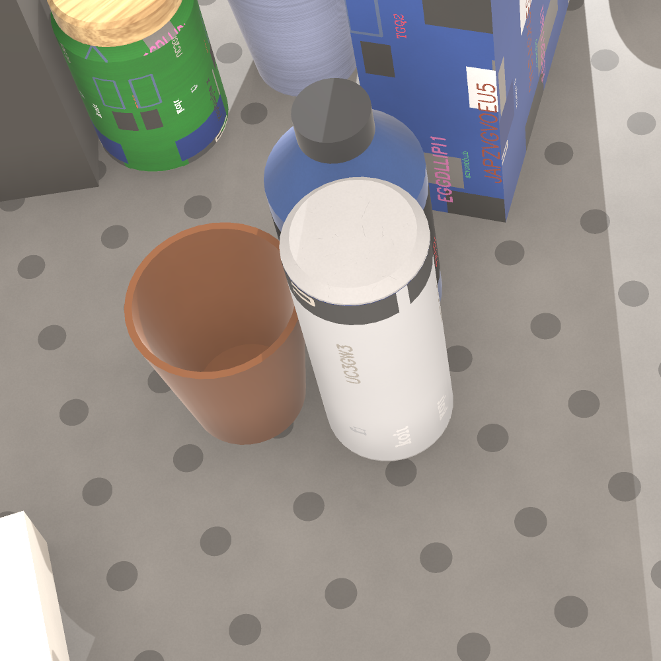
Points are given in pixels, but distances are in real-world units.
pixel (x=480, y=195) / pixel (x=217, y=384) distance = 0.162 m
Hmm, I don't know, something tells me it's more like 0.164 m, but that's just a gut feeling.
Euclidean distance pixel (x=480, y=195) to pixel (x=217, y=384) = 0.162 m
